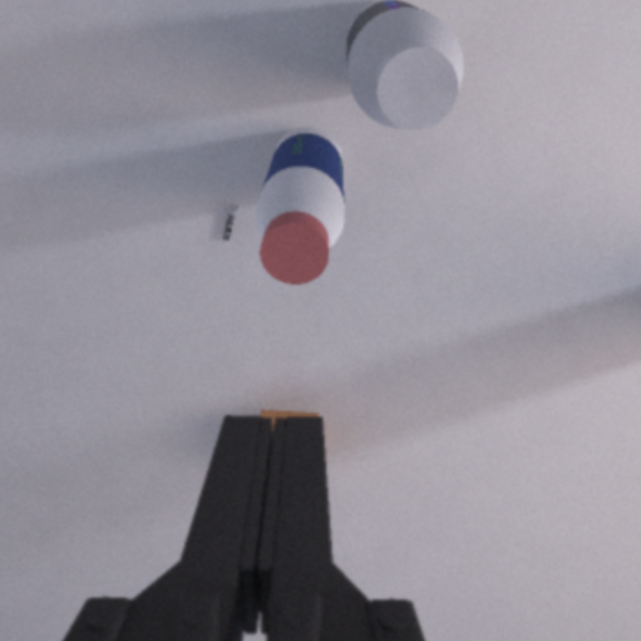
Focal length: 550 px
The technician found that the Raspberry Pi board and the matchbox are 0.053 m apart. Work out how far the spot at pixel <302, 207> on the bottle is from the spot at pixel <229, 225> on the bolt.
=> About 0.134 m.
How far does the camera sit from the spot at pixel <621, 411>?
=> 0.458 m, roughly.
